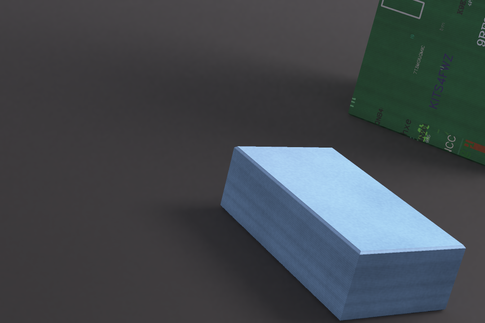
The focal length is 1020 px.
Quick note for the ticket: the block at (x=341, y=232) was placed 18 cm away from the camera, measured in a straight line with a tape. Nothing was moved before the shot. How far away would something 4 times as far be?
72 cm
